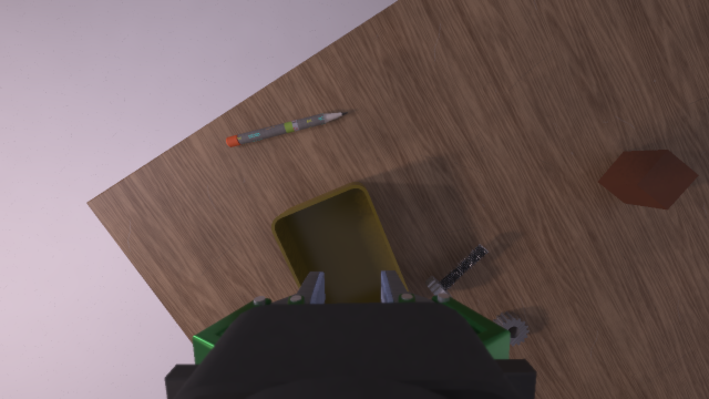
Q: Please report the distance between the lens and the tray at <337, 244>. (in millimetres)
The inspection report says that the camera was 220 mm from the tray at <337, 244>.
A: 220 mm.
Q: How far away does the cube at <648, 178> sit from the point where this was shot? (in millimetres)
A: 185 mm.
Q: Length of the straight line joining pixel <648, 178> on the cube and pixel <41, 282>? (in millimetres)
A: 1335 mm.
